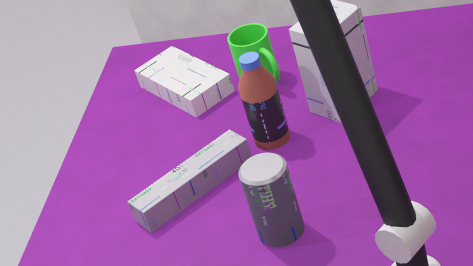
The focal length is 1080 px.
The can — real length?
0.13 m.

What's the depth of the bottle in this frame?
1.61 m.

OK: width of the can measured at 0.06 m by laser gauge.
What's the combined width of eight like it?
0.48 m.

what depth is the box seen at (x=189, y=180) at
1.48 m.

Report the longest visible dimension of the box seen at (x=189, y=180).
0.19 m.

